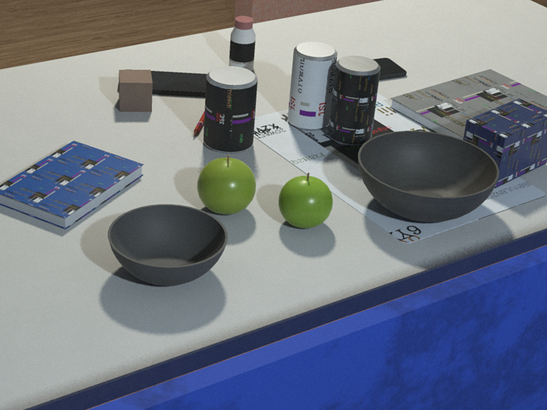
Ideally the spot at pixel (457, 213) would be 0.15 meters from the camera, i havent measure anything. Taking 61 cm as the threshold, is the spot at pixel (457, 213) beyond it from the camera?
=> yes
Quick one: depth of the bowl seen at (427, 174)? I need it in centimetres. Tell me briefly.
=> 162 cm or so.
